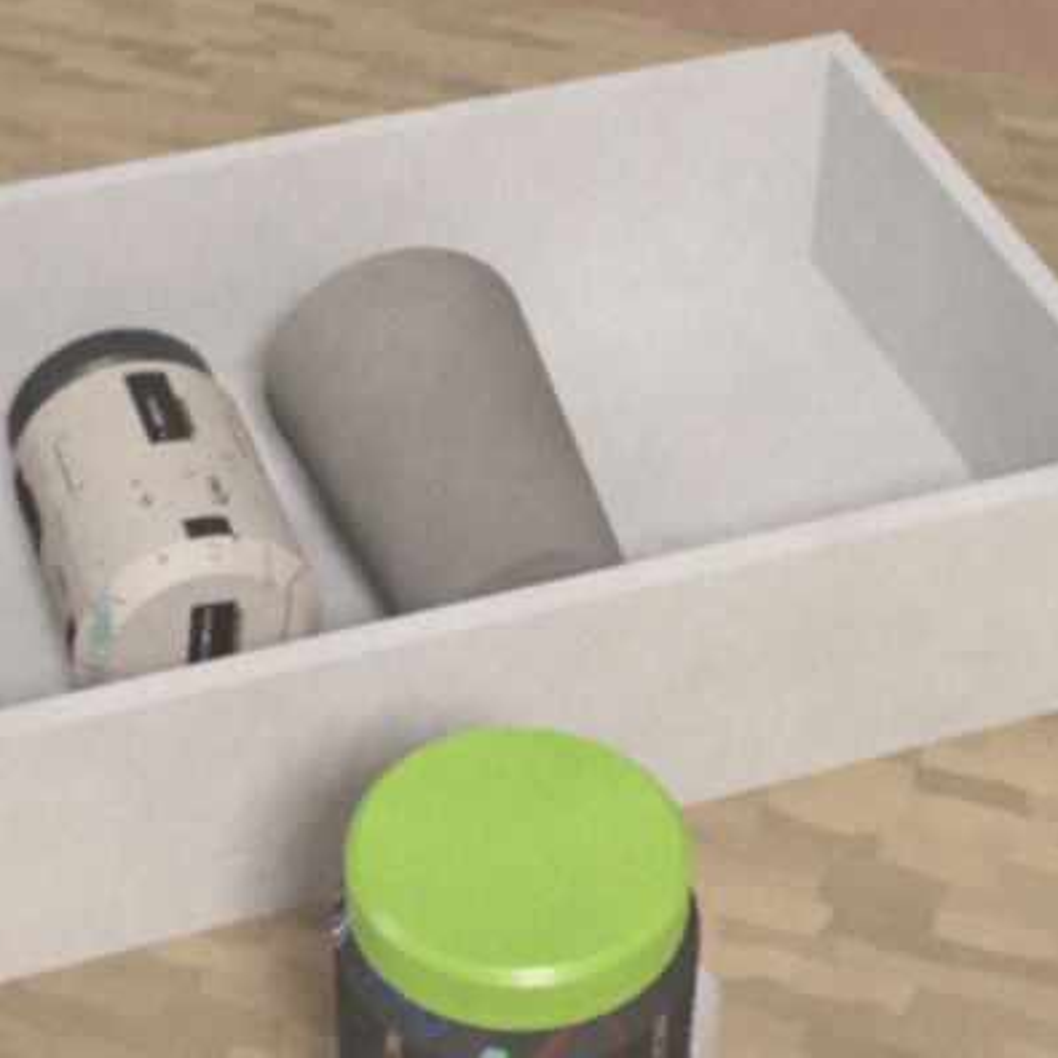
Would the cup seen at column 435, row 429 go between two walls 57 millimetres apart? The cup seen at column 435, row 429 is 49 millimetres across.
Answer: yep
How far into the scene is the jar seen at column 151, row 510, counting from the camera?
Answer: That's 494 millimetres.
